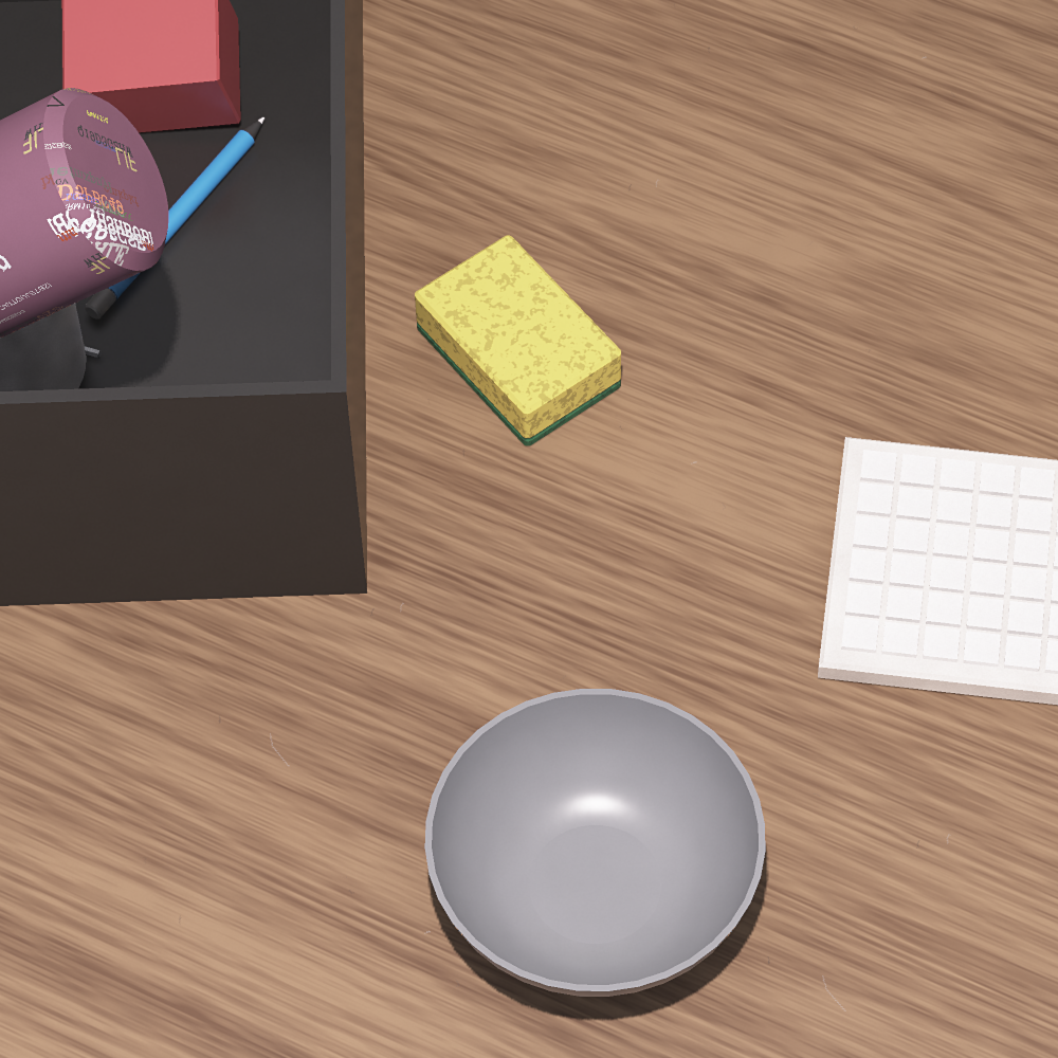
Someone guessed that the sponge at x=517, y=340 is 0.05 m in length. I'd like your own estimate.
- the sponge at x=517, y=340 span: 0.1 m.
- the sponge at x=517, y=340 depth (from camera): 1.81 m.
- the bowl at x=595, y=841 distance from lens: 1.69 m.
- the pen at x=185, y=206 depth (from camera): 1.88 m.
